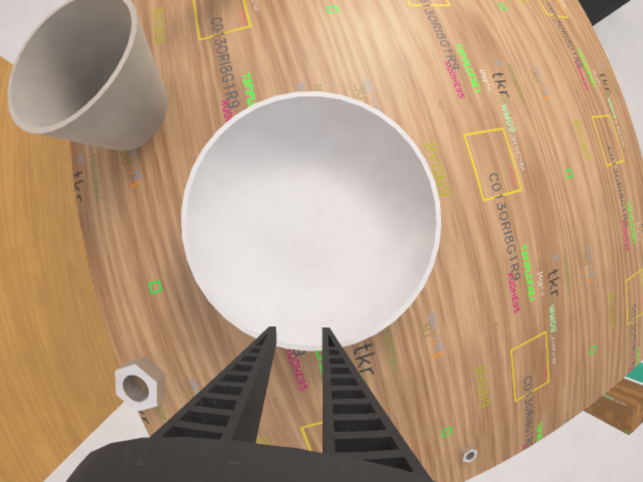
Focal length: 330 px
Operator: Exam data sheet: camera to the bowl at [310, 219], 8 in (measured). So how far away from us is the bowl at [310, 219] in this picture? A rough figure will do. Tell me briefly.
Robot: That's 8 in.
